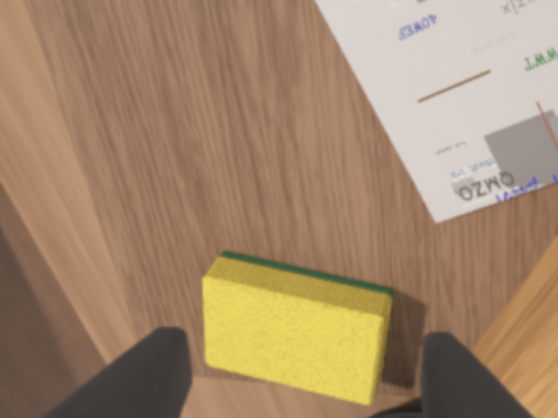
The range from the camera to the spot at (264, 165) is 425 mm.
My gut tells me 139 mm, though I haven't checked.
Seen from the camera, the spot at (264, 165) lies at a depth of 425 mm.
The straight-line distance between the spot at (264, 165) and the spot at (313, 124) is 40 mm.
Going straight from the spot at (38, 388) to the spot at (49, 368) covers 91 mm.
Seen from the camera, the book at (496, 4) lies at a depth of 328 mm.
